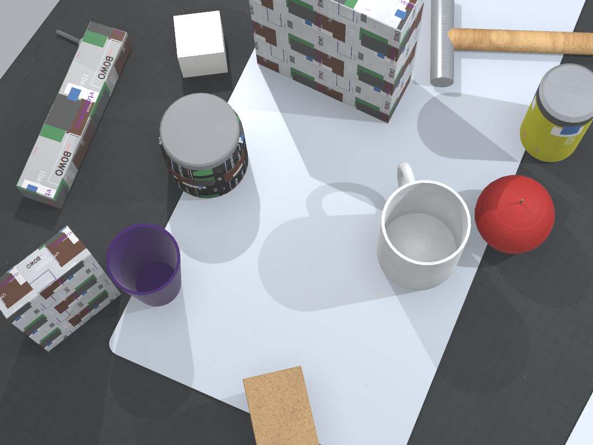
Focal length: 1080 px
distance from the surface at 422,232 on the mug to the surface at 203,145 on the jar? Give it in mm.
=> roughly 258 millimetres
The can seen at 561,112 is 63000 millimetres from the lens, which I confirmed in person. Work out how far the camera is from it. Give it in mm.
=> 63000 millimetres can't be right. It looks like about 1096 millimetres.
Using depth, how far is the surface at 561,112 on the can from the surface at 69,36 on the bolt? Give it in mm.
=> roughly 568 millimetres
